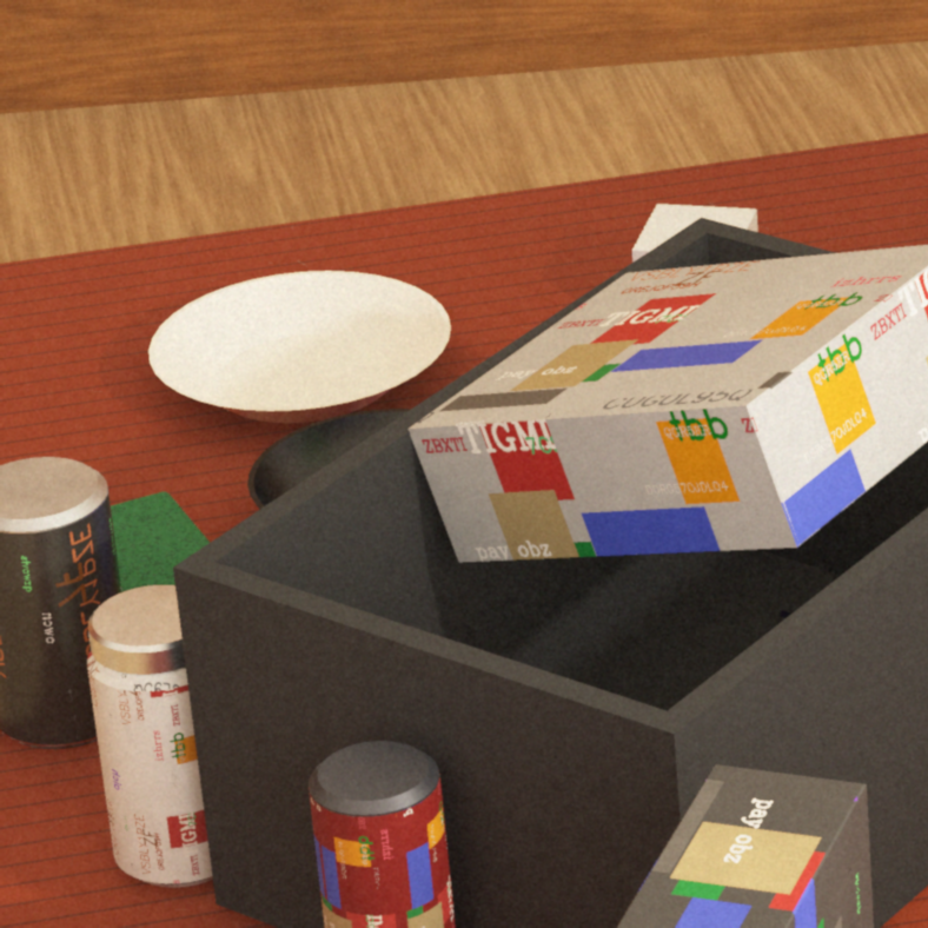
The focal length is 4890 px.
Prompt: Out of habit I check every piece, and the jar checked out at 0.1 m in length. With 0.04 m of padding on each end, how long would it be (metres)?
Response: 0.18 m.

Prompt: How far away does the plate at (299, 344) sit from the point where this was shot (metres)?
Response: 1.97 m.

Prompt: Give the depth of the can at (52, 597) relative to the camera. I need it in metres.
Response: 1.68 m.

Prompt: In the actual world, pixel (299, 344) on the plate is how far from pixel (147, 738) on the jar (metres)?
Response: 0.39 m.

